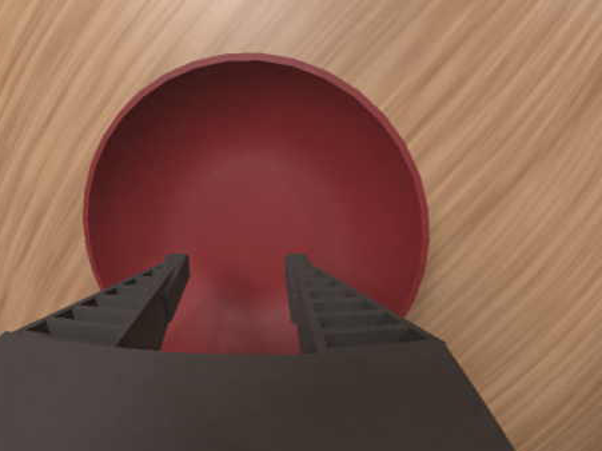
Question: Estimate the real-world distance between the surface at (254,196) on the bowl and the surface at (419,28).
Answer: about 11.4 centimetres

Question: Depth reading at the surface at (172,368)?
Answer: about 5.3 centimetres

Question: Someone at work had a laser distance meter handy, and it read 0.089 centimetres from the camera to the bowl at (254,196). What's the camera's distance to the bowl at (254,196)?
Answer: 0.089 centimetres can't be right. It looks like about 16.6 centimetres.

